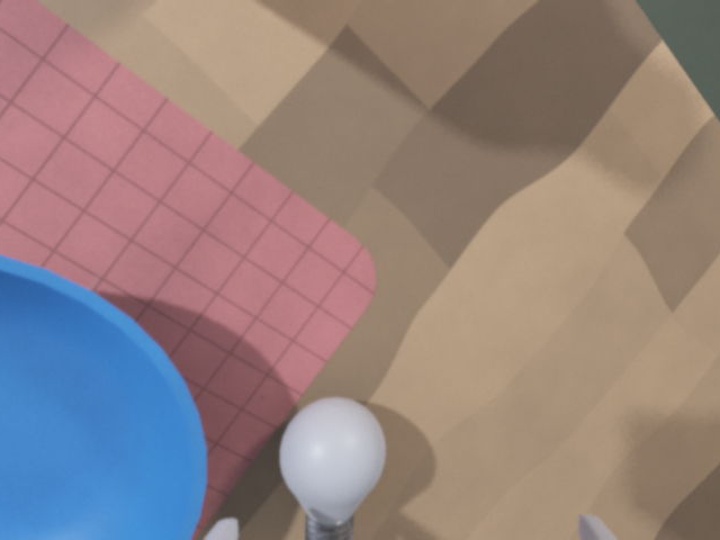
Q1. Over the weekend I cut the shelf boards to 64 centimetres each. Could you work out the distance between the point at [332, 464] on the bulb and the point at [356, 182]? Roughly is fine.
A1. It's about 8 centimetres.

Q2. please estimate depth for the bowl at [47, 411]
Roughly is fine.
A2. It's about 12 centimetres away.

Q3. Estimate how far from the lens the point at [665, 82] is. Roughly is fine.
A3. Around 14 centimetres.

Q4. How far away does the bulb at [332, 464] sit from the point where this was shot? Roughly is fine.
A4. Estimated at 11 centimetres.

